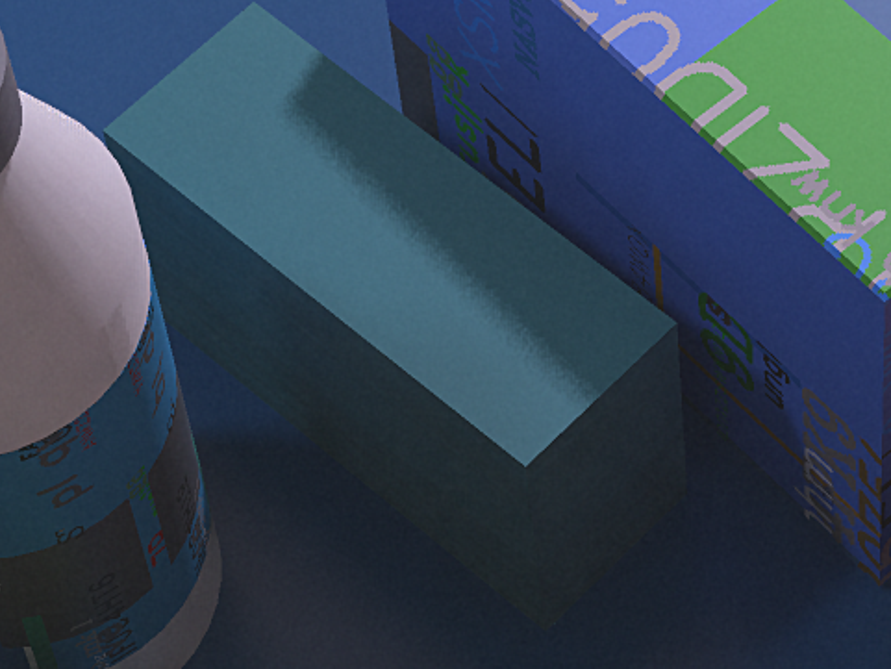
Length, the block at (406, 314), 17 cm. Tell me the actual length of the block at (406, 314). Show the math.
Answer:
Physical span = 17.0 cm, as given
There's nothing to calculate: the length is 17.0 cm.
